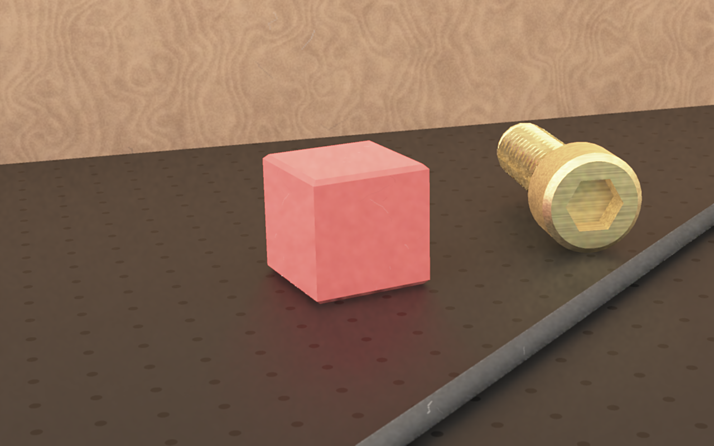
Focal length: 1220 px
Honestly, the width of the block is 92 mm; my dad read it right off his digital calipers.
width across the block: 92 mm
